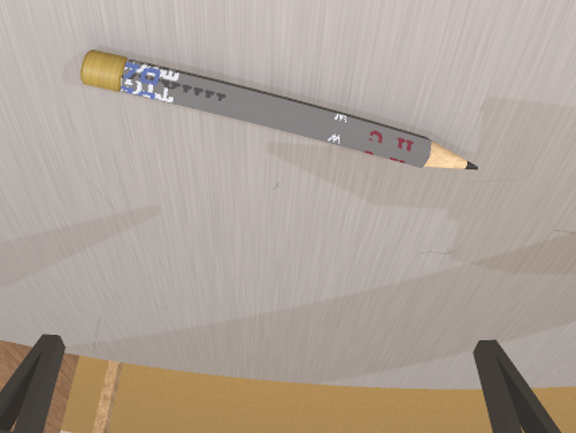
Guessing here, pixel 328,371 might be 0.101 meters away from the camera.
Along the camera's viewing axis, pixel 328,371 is 0.313 meters out.
